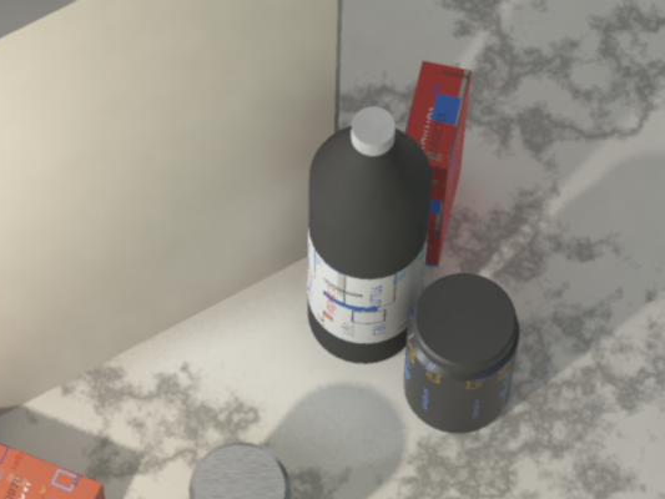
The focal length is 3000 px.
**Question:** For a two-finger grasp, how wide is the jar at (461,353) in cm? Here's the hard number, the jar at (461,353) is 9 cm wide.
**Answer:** 9 cm.

